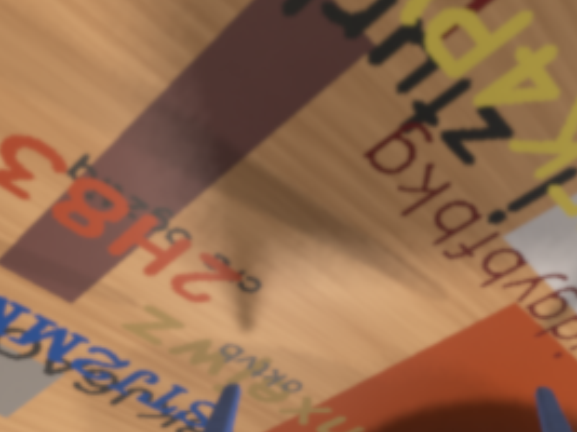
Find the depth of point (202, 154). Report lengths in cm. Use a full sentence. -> Along the camera's viewing axis, point (202, 154) is 10.4 centimetres out.
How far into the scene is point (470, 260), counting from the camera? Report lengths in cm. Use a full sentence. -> The distance from the camera to point (470, 260) is 11.2 centimetres.
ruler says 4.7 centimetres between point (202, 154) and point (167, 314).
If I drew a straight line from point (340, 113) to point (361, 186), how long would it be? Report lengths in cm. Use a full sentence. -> The Euclidean distance from point (340, 113) to point (361, 186) measures 1.6 centimetres.
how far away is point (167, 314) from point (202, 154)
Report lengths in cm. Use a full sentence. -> A straight line from point (202, 154) to point (167, 314) would be 4.7 centimetres long.
